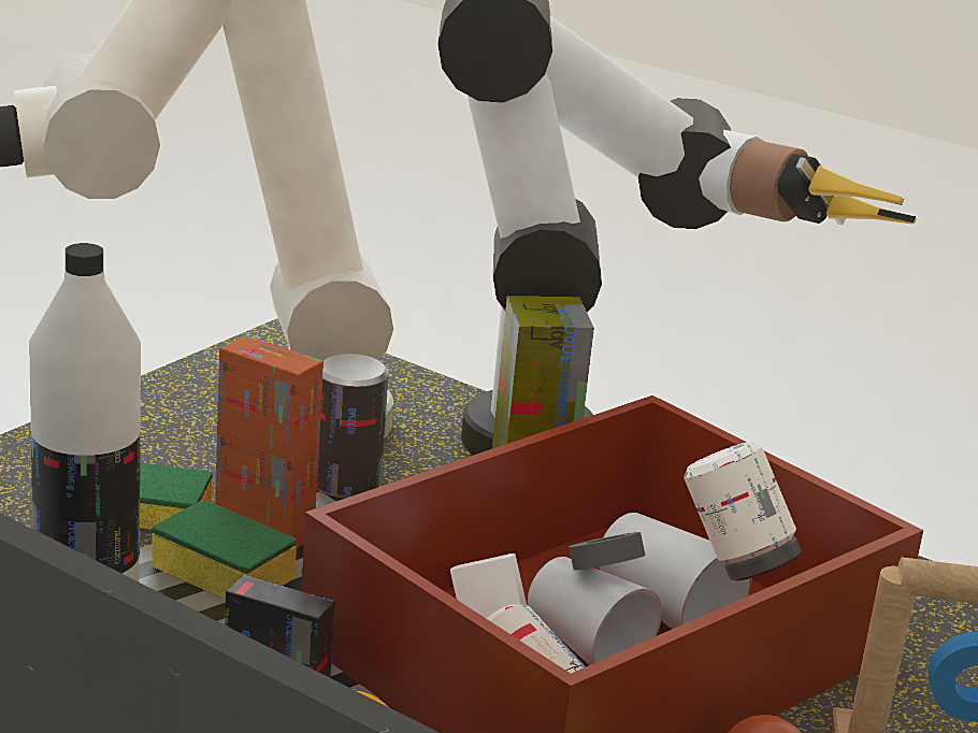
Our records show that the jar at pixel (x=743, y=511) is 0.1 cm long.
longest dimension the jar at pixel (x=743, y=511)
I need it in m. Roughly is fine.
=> I think there's been a mix-up: it looks like 0.1 m, not 0.1 cm.
